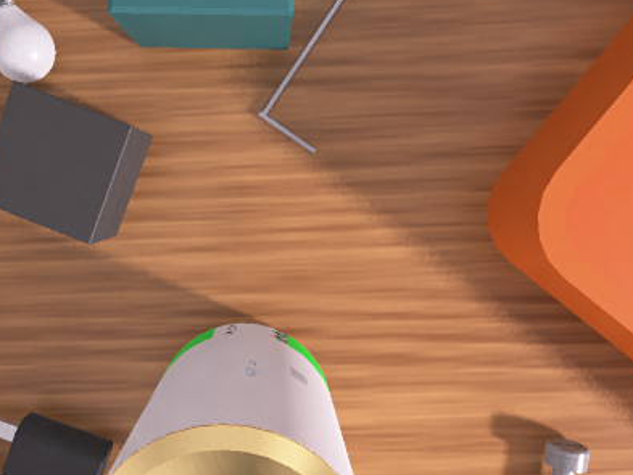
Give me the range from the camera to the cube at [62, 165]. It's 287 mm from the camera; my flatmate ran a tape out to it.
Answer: 287 mm.
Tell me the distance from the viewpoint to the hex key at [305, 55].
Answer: 340 mm.
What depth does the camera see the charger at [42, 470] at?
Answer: 326 mm.
